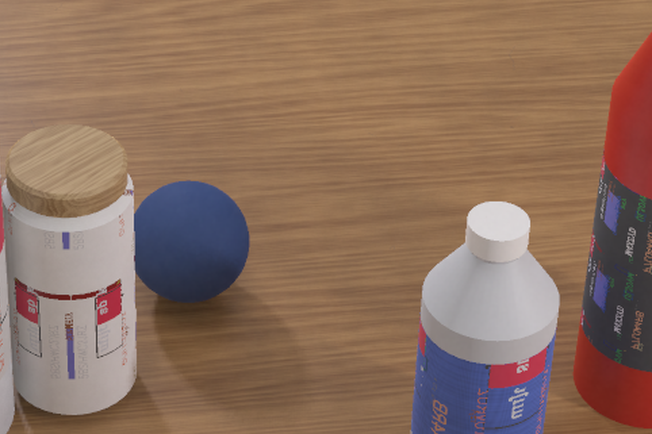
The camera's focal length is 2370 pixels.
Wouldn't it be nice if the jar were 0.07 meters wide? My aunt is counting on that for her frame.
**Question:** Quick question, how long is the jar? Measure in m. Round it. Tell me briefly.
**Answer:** 0.15 meters.

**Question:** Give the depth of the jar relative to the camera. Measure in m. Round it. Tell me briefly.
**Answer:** 1.17 meters, roughly.

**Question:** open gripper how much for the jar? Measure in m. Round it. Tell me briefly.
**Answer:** I'd estimate 0.06 meters.

